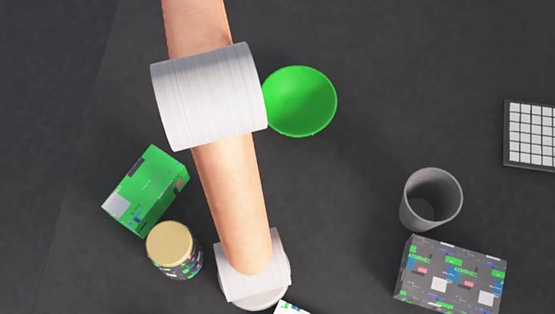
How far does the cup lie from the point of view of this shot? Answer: I'd estimate 100.5cm.
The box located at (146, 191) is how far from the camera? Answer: 95.5cm from the camera.
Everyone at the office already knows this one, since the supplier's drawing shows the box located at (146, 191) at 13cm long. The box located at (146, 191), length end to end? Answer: 13cm.
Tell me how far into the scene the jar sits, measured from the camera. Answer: 84.3cm from the camera.
